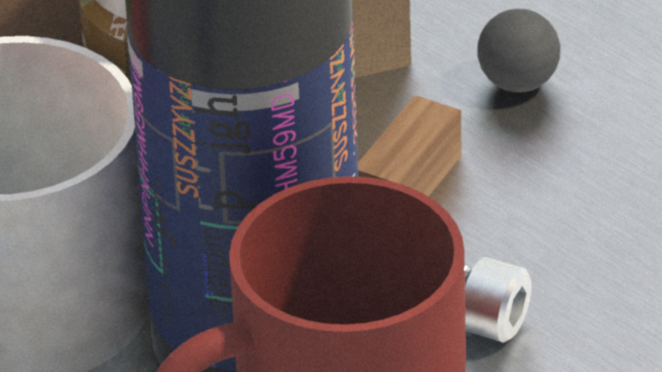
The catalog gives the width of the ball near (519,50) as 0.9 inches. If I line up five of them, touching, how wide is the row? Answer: 4.5 inches
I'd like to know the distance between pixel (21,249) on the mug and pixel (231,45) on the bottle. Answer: 3.6 inches
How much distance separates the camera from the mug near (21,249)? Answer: 38.5 inches
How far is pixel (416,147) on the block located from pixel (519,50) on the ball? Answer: 1.9 inches
